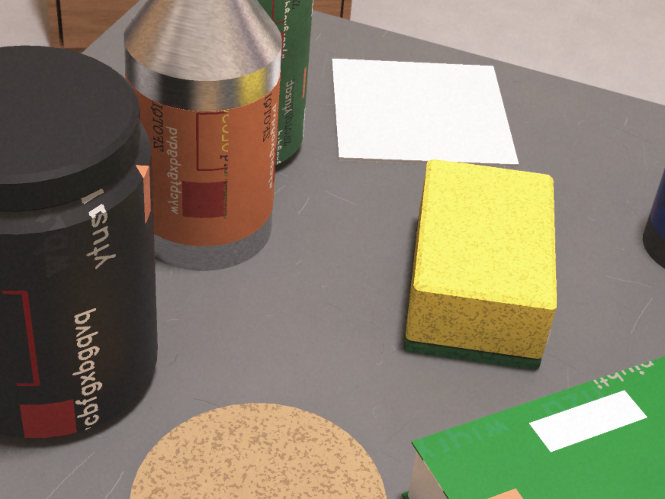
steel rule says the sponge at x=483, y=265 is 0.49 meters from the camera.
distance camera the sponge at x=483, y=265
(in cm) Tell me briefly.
49 cm from the camera.

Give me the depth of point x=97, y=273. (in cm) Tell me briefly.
Depth: 40.5 cm.

